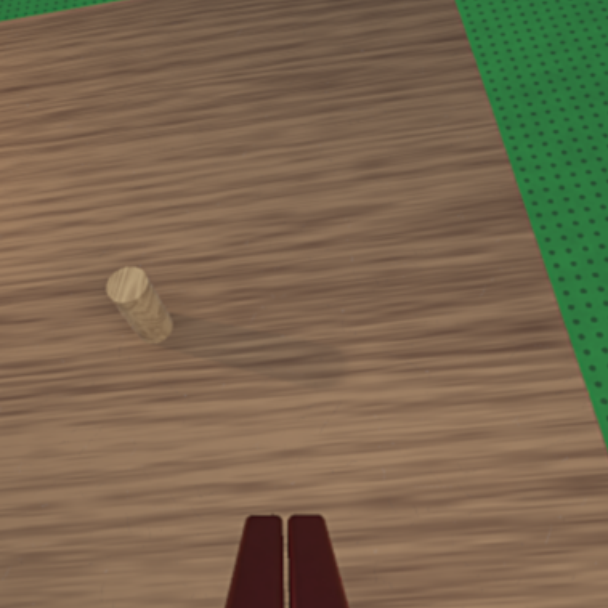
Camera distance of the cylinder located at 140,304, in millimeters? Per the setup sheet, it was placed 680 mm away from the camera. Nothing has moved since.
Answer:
Using the given value, 680 mm.
